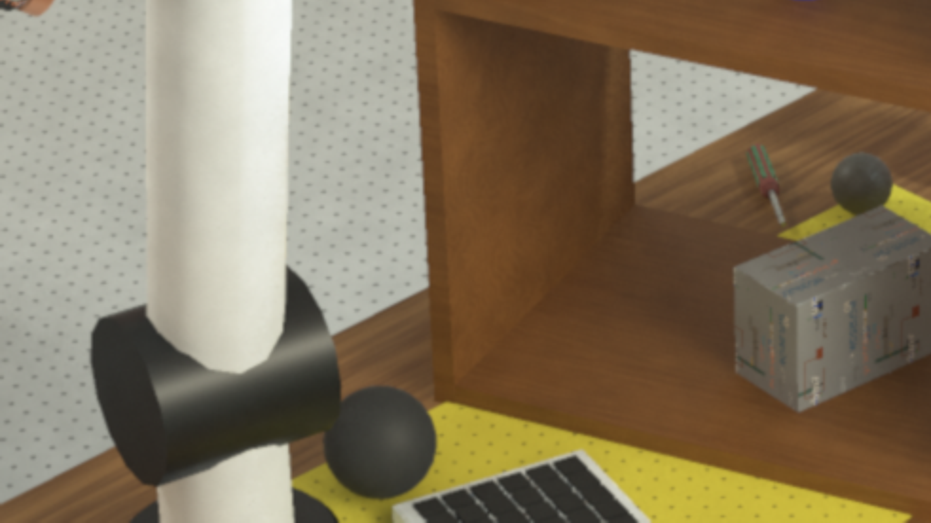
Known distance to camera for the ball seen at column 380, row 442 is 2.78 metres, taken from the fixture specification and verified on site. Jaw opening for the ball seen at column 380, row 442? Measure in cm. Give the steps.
Depth = 278.0 cm (as stated)
Opposite edges: (337, 421), (429, 466)
Apparent size = sqrt((429 - 337)^2 + (466 - 421)^2) = 102 px
Focal length ≈ 4560 px
Physical size = depth * apparent size / focal length = 278.0 * 102 / 4560 = 6.2 cm
